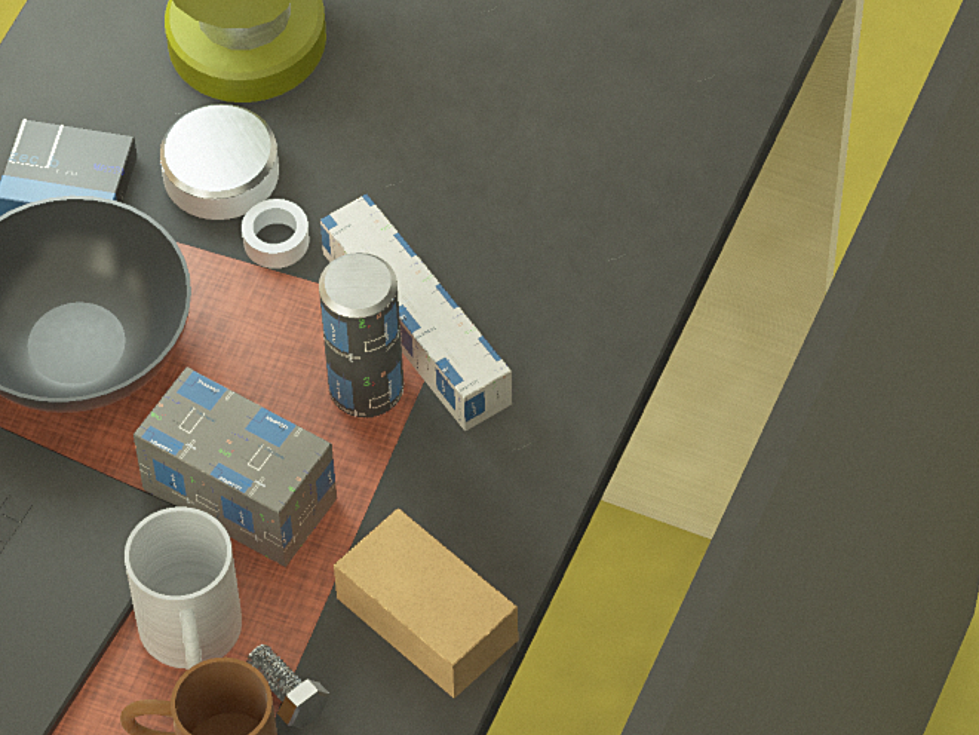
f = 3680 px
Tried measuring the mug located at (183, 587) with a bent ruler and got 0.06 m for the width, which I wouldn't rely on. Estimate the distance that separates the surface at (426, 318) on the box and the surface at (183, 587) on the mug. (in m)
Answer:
0.26 m.
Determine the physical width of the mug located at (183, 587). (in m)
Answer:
0.07 m.
